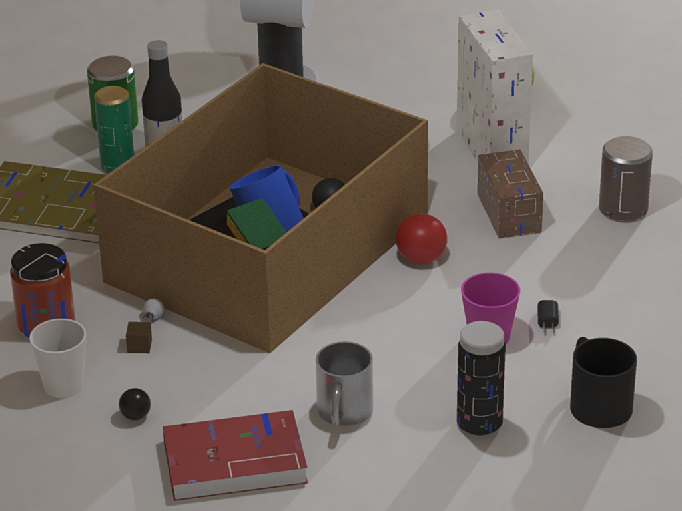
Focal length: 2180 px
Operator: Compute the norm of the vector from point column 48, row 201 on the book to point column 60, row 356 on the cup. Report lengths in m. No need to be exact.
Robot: Approximately 0.5 meters
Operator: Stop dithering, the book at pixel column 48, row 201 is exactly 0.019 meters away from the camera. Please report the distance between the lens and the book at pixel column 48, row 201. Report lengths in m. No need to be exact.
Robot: It looks closer to 3.3 meters, so I'd double-check that 0.019 meters.
